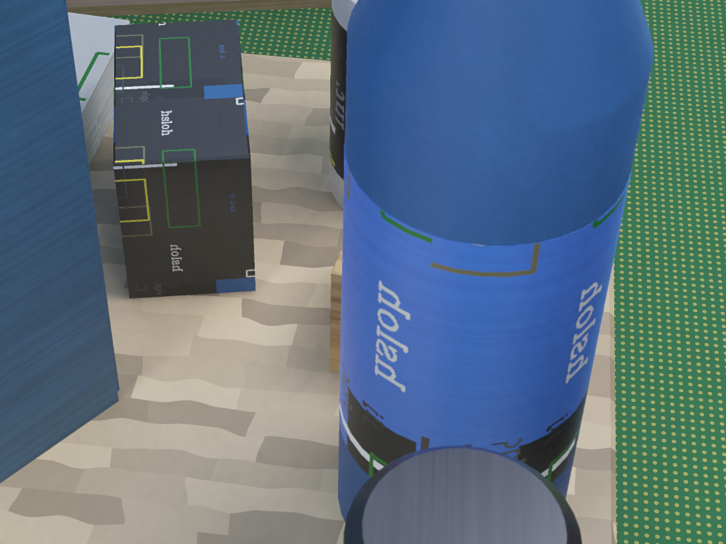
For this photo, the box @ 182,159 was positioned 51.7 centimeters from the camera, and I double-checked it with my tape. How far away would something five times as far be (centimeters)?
258.5 centimeters
